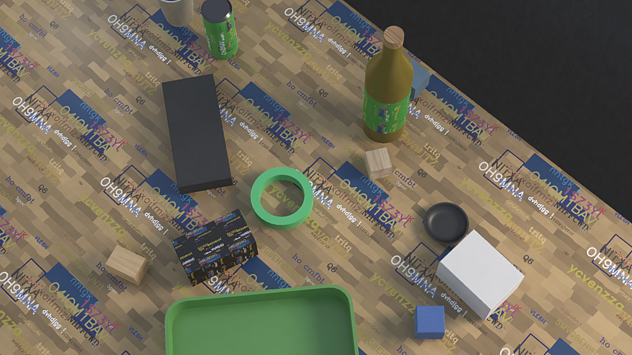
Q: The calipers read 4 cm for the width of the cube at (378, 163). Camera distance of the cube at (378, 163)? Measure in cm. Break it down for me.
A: Physical size ≈ 4.0 cm (from the question)
Endpoints: (366, 166), (390, 161)
Apparent size = sqrt((390 - 366)^2 + (166 - 161)^2) = 25 px
Focal length ≈ 1010 px
Depth = focal length * physical size / apparent size = 1010 * 4.0 / 25 = 161.6 cm
